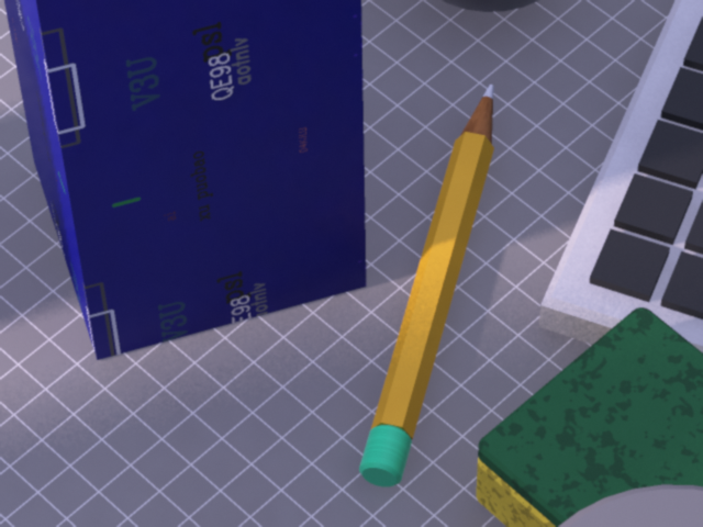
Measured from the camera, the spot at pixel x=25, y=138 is 28.7 inches away.
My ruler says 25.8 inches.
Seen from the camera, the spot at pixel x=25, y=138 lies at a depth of 25.8 inches.
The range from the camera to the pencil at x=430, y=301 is 24.2 inches.
